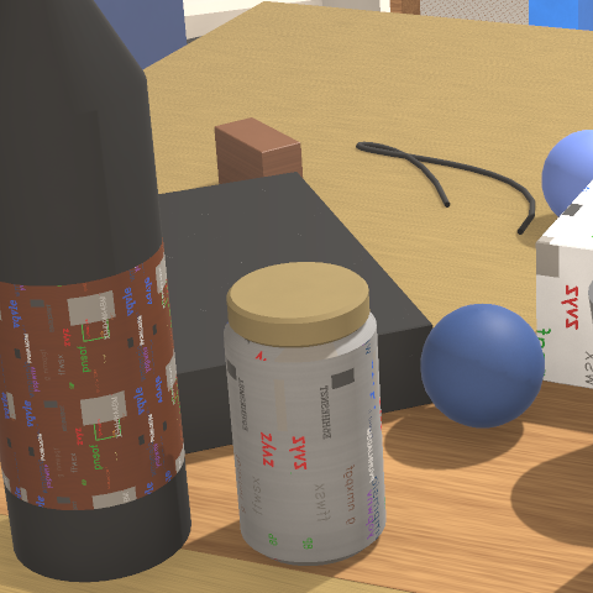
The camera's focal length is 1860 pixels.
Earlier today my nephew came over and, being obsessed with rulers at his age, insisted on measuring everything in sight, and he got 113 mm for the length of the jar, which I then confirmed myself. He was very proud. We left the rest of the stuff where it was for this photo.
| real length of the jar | 113 mm. |
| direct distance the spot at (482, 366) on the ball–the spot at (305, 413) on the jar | 115 mm. |
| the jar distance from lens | 664 mm. |
